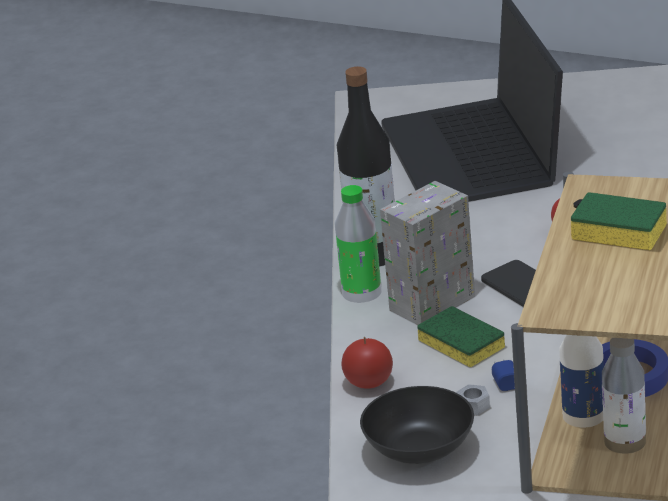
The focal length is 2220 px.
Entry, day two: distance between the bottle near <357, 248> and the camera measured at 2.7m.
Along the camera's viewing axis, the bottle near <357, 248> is 2.7m out.
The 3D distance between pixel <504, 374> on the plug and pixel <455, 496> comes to 0.2m.
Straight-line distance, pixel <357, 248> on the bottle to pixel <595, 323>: 0.5m.
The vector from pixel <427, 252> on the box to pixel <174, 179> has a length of 2.2m.
